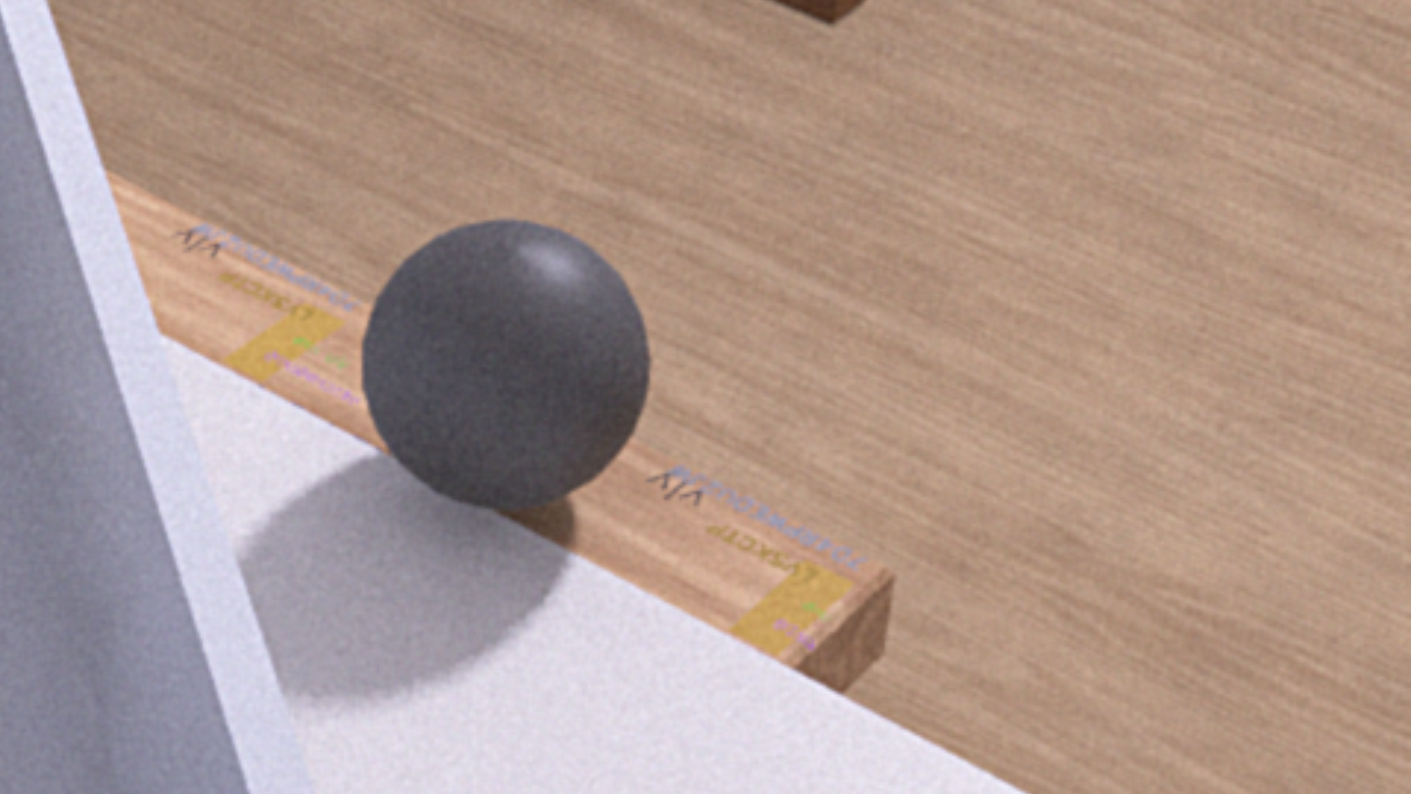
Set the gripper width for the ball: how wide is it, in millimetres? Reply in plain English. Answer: Somewhere near 64 millimetres.
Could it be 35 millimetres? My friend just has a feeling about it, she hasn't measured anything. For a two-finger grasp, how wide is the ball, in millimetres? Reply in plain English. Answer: I'd put it at 64 millimetres.
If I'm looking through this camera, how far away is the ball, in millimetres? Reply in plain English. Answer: Roughly 738 millimetres.
